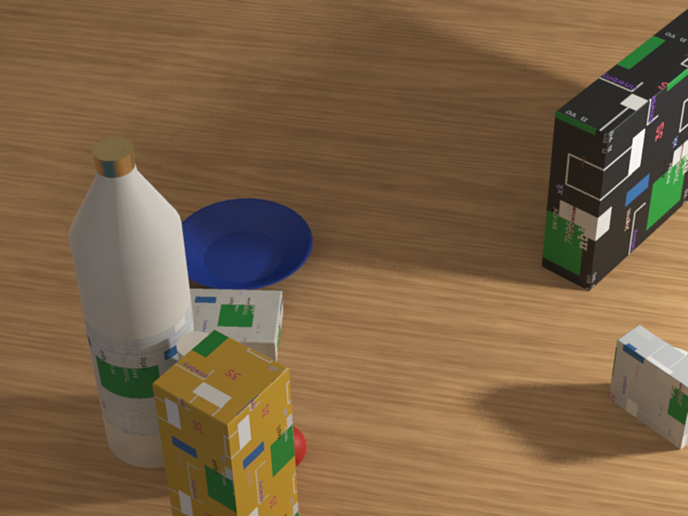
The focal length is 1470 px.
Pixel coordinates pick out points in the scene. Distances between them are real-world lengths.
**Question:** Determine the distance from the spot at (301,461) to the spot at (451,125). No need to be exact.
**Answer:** About 0.53 m

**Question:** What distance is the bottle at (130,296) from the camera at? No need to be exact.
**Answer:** About 1.14 m

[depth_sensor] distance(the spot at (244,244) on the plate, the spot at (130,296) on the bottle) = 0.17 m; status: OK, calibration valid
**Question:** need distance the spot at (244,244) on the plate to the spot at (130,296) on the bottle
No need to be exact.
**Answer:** 0.17 m

